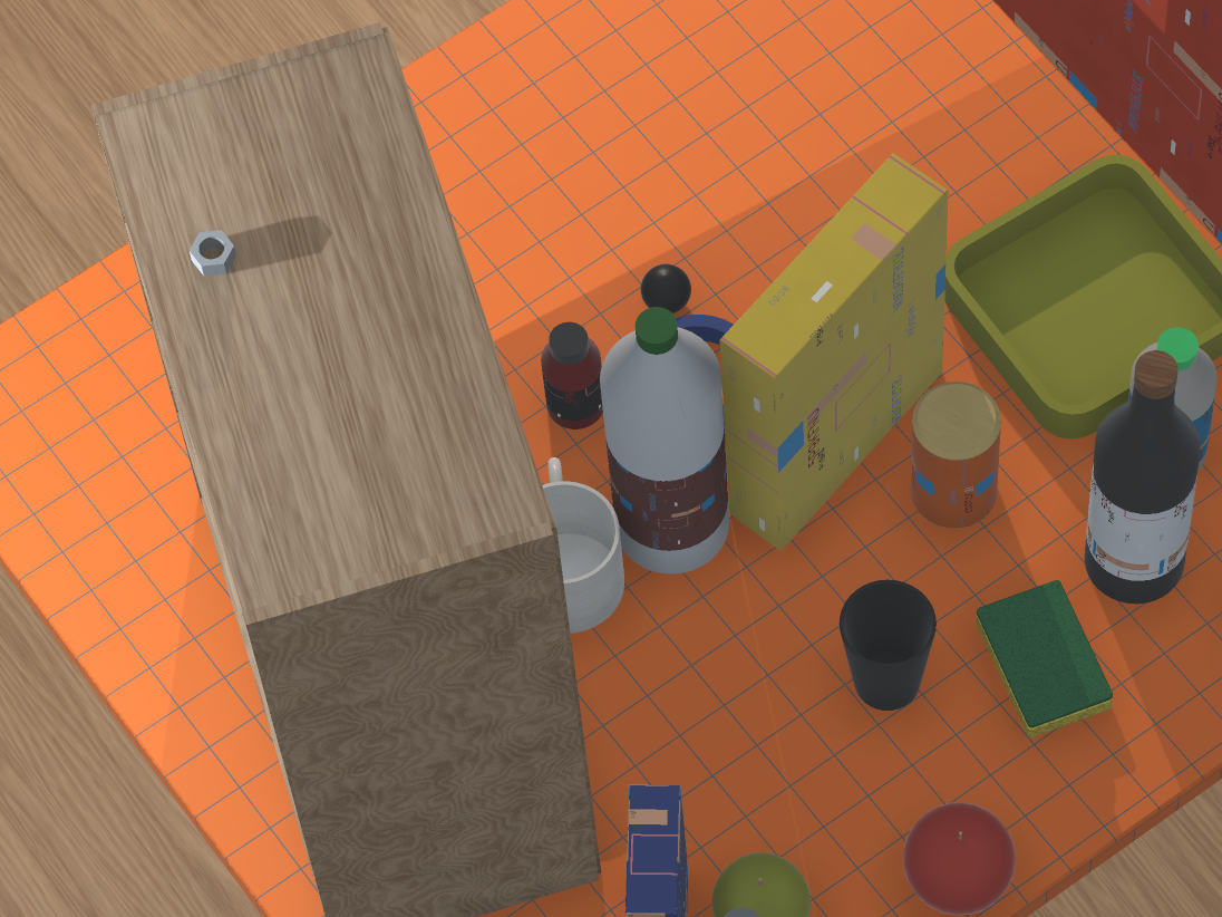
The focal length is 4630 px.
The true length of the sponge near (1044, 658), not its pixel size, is 0.11 metres.
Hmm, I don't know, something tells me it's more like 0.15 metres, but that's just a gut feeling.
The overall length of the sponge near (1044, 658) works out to 0.11 metres.
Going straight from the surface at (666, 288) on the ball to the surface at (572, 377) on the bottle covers 0.13 metres.
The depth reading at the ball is 3.62 metres.
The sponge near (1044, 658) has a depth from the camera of 3.46 metres.
